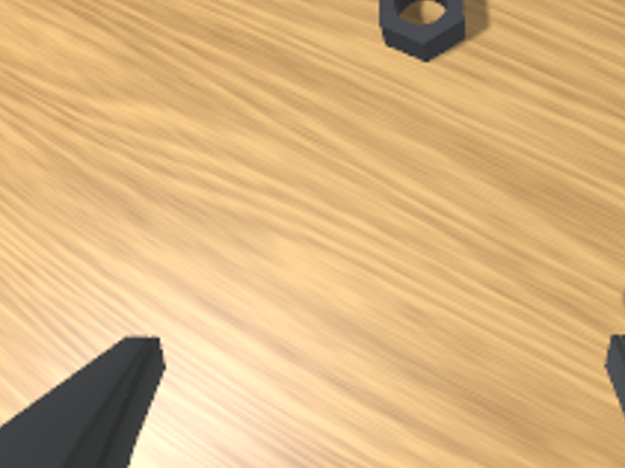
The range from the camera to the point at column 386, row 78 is 31.7 cm.
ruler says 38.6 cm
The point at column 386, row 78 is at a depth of 38.6 cm.
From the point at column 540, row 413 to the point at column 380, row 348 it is 8.9 cm.
